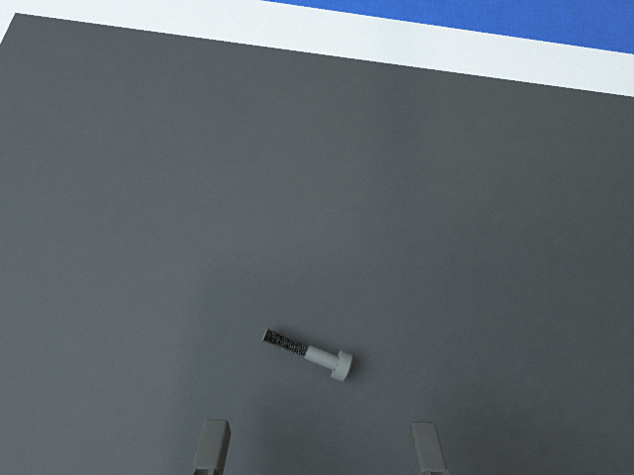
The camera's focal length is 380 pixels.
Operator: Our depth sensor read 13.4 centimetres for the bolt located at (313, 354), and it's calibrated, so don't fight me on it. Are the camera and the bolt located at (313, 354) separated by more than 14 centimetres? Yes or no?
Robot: No
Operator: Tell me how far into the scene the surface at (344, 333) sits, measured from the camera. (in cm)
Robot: 14.5 centimetres
